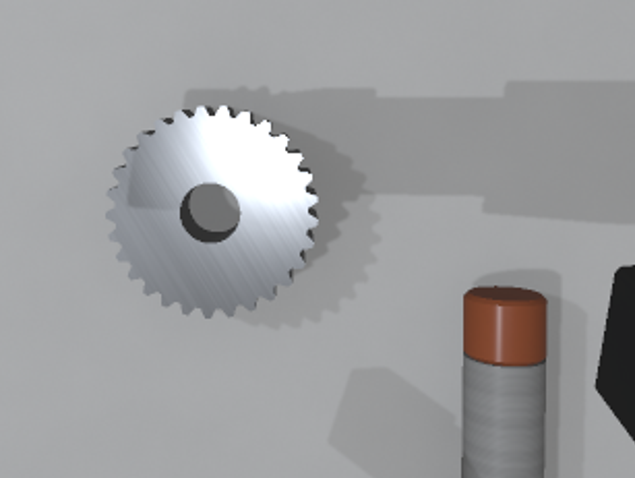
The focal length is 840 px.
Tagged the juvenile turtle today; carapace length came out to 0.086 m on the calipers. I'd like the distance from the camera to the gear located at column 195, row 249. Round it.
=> 0.19 m.
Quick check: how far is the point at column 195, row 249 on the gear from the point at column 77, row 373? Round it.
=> 0.05 m.
